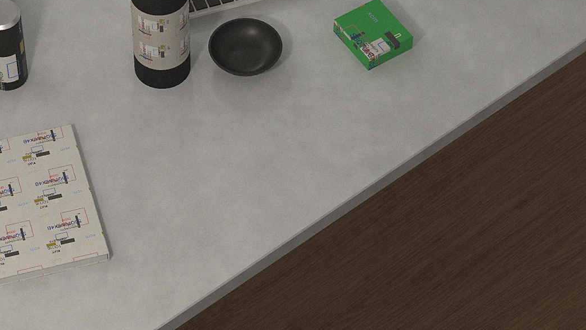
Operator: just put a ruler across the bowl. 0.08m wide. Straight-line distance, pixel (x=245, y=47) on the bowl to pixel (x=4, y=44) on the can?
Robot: About 0.27m.
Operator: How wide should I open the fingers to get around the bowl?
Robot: 0.08m.
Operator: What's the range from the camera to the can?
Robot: About 2.23m.
